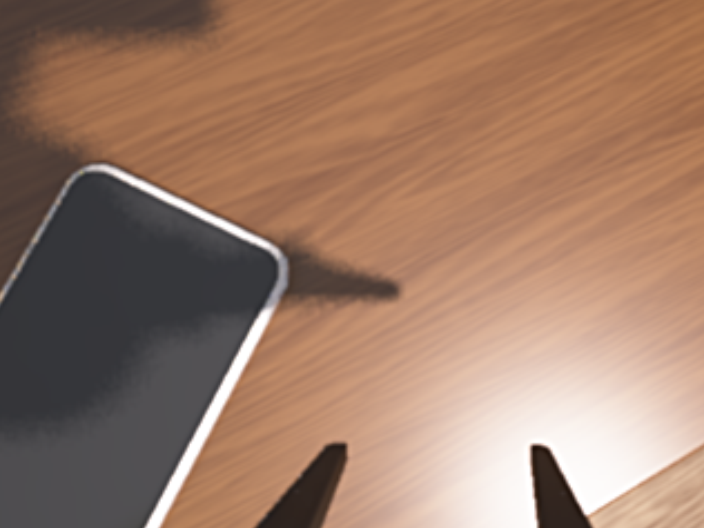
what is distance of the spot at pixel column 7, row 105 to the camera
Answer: 0.247 meters
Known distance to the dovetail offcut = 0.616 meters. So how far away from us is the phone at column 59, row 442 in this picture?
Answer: 0.227 meters
